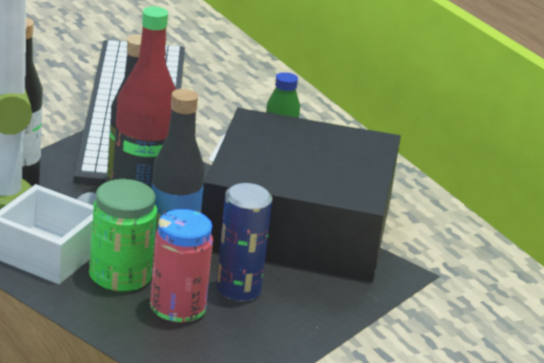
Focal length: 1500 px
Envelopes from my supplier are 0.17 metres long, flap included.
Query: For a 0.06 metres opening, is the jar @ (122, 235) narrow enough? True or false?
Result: false
